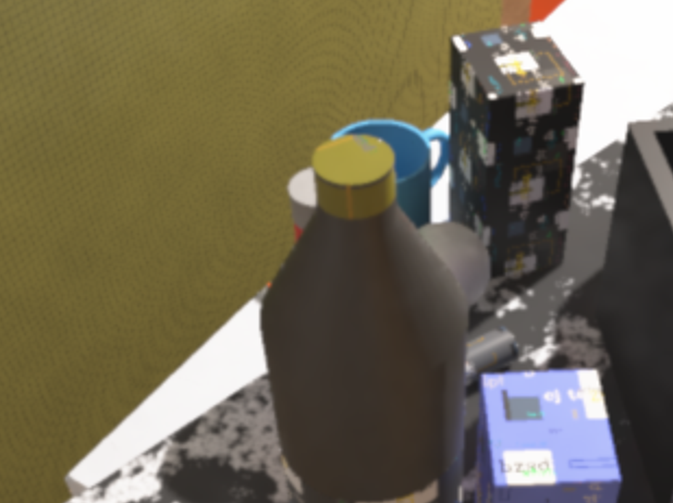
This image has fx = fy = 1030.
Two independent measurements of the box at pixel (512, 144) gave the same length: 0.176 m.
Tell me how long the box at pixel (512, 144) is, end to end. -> 0.176 m
